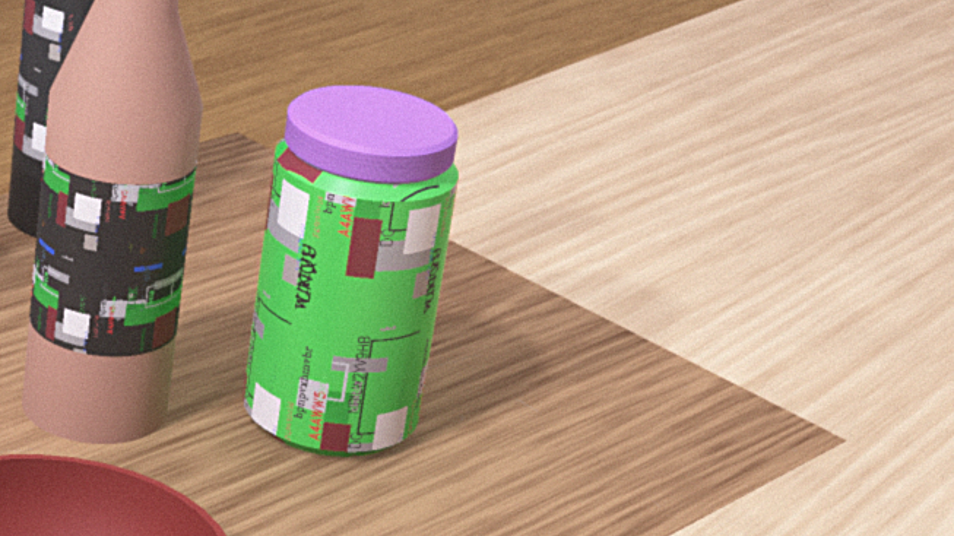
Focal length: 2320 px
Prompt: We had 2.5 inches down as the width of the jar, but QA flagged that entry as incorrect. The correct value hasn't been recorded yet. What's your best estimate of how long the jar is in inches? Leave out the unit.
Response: 5.9

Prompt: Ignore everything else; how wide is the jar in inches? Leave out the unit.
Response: 2.8

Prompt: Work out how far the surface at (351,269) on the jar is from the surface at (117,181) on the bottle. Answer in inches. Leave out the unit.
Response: 3.9

